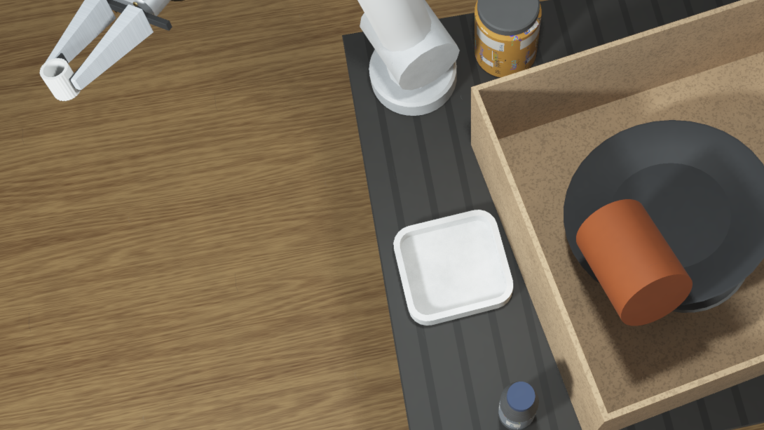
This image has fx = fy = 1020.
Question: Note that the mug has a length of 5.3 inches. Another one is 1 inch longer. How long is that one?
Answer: 6.3 inches

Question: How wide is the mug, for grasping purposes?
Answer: 3.3 inches

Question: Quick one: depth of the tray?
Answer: 50.7 inches

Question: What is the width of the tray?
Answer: 5.3 inches

